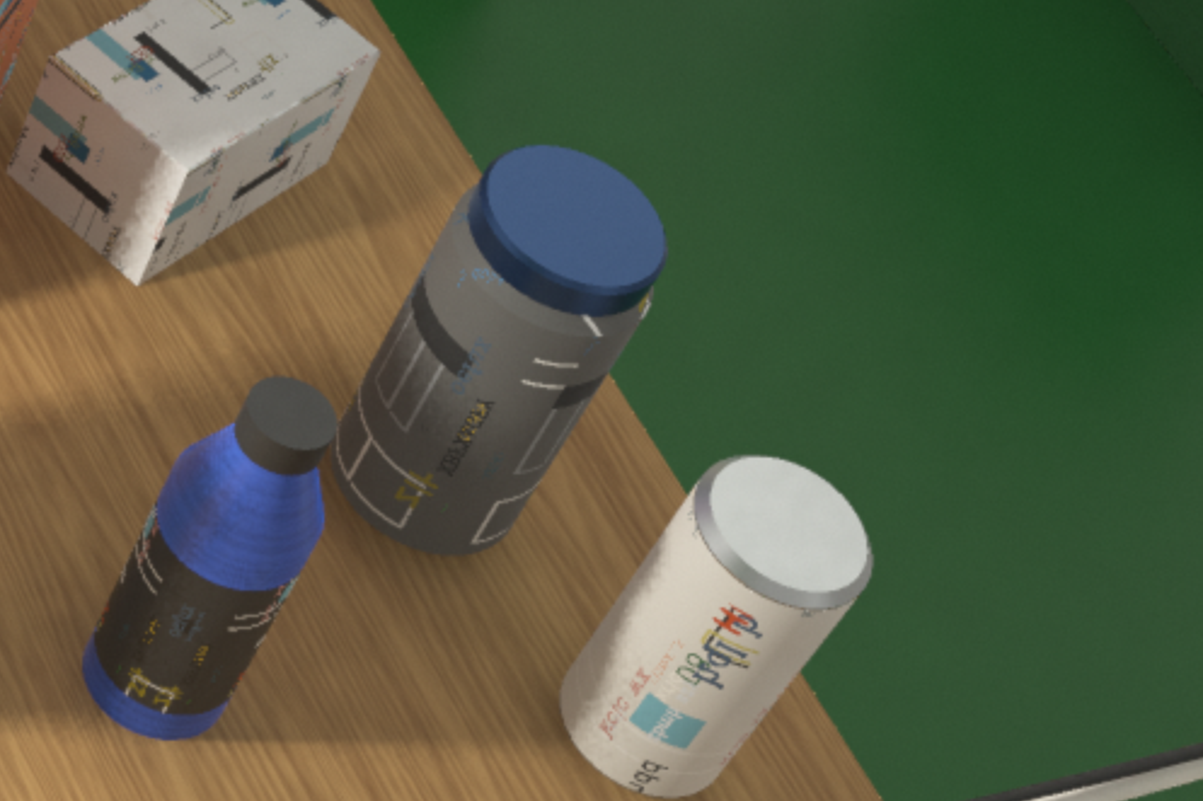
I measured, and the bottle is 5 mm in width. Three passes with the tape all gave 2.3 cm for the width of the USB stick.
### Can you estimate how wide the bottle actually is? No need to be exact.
It looks closer to 5 cm, so I'd double-check that 5 mm.

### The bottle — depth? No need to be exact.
99 cm

